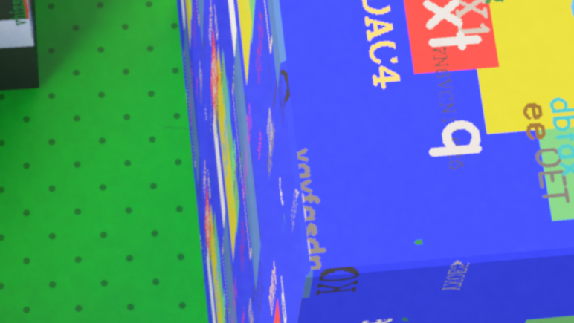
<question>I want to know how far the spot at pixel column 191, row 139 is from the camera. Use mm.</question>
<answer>Roughly 640 mm</answer>
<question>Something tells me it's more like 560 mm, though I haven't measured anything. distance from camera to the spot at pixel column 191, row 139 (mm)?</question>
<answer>Roughly 640 mm</answer>
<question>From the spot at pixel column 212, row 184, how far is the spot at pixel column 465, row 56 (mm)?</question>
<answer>Roughly 225 mm</answer>
